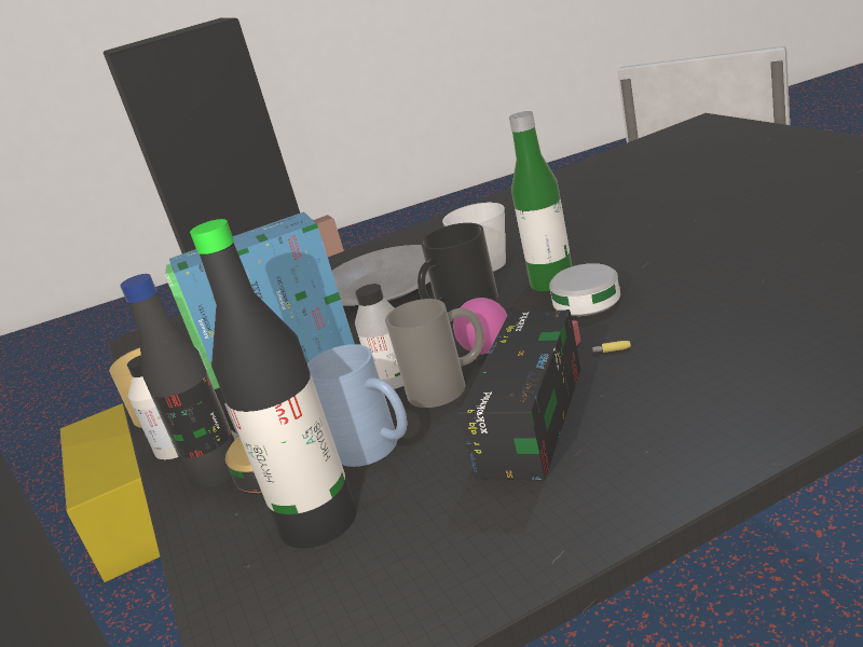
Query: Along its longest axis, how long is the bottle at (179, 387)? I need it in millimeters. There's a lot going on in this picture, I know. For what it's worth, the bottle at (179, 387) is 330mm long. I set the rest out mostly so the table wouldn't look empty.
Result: 330 mm.
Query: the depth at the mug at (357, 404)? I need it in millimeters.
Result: 1164 mm.
